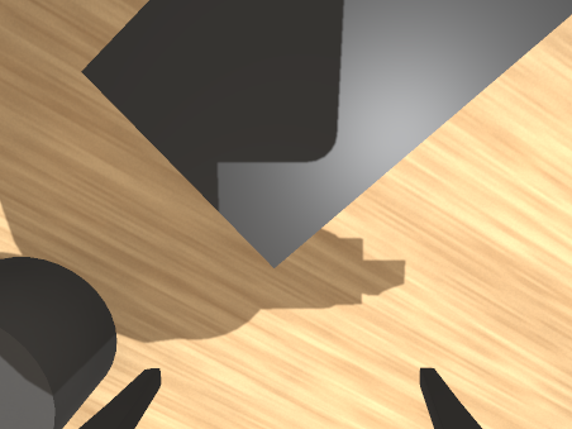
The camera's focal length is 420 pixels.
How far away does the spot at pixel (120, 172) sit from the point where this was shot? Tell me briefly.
Estimated at 0.144 meters.
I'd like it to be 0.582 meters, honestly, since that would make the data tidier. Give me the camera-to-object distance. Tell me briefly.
The spot at pixel (120, 172) sits about 0.144 meters away.
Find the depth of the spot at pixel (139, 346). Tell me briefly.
About 0.16 meters.
